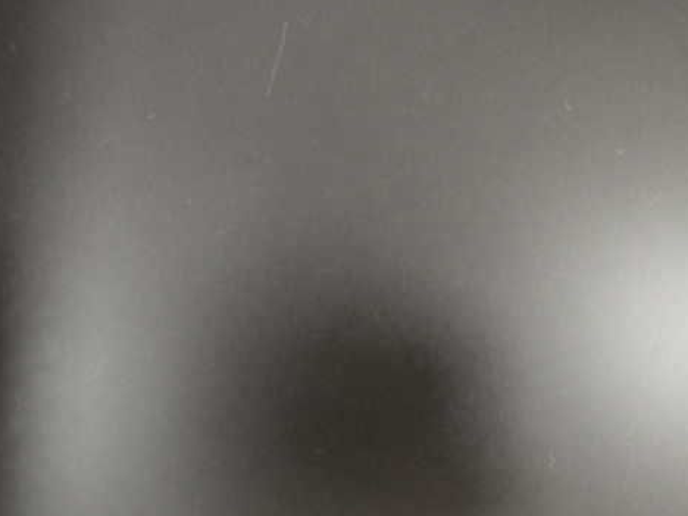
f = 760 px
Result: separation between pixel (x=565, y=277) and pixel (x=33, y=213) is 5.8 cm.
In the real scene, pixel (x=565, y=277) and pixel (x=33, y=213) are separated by 5.8 cm, point to point.
